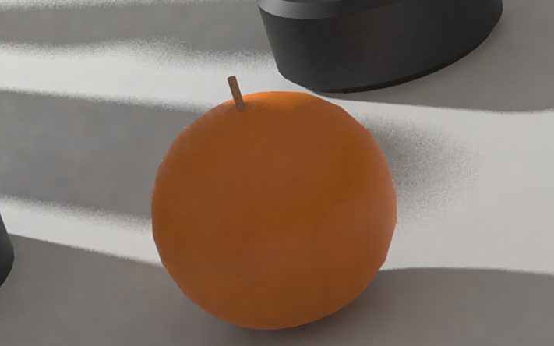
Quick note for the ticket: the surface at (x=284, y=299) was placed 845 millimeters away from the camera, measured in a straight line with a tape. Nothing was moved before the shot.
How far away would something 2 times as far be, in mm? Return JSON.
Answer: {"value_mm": 1690}
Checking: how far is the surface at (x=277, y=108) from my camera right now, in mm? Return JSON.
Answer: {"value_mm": 856}
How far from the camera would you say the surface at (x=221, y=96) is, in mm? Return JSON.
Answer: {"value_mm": 1106}
